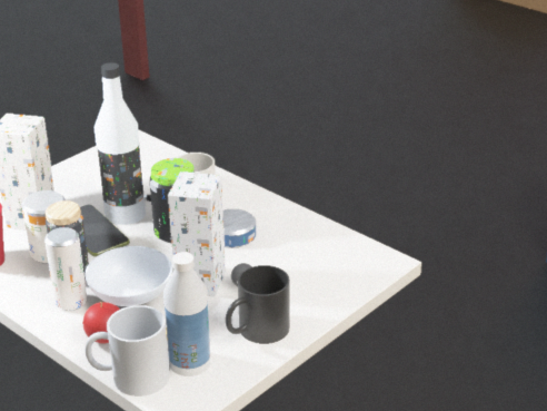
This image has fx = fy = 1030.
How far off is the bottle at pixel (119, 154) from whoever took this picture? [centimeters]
183cm.
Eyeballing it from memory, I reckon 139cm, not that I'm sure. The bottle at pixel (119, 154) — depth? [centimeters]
183cm.
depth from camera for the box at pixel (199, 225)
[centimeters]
165cm.
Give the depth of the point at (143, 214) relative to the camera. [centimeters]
193cm.
